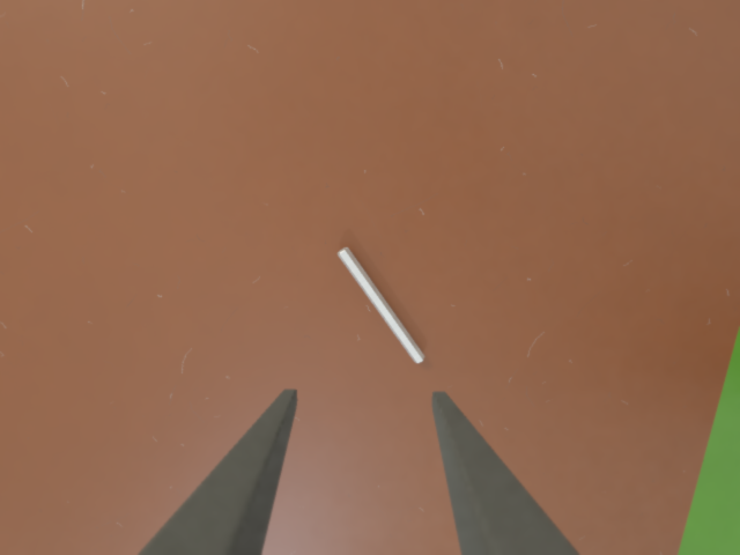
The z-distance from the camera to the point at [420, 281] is 20.8 centimeters.
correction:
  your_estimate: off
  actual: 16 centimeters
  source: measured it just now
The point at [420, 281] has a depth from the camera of 16 centimeters.
